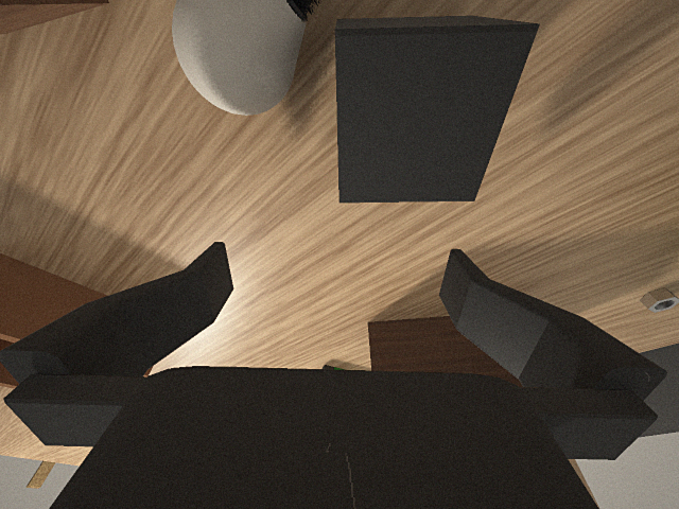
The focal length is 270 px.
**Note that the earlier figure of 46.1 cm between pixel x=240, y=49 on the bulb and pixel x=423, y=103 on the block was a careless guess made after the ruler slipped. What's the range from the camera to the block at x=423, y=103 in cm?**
5.8 cm.

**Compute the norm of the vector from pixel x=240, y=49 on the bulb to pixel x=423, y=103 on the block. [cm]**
4.1 cm.

